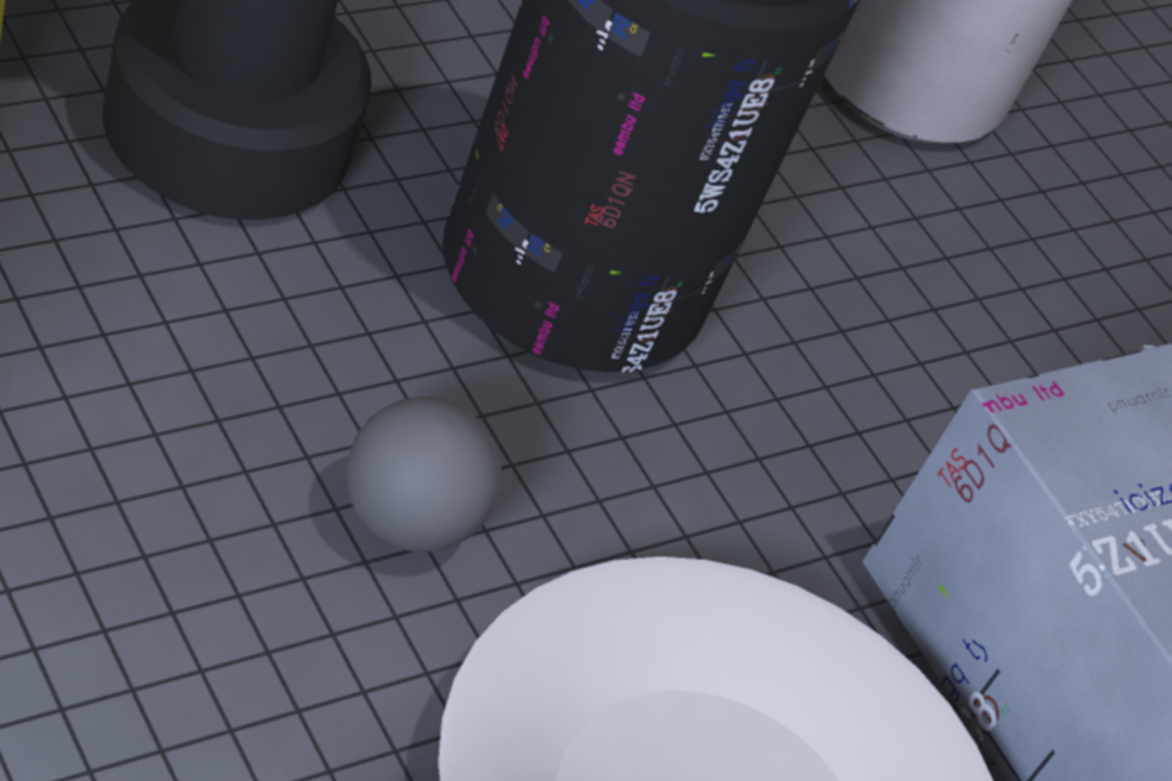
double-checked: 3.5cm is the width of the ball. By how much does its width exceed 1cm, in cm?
2.5cm

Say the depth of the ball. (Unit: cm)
around 51.4cm

